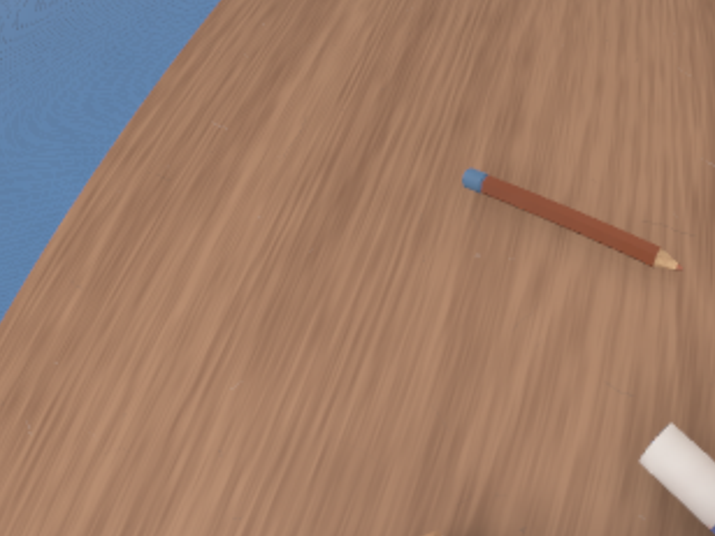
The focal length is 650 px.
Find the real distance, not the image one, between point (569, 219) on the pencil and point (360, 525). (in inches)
4.8
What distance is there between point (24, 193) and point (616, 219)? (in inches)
68
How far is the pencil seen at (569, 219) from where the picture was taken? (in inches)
8.5
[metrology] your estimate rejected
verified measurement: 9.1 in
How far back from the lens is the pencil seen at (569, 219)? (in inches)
9.1
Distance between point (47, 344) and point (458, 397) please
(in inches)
7.3
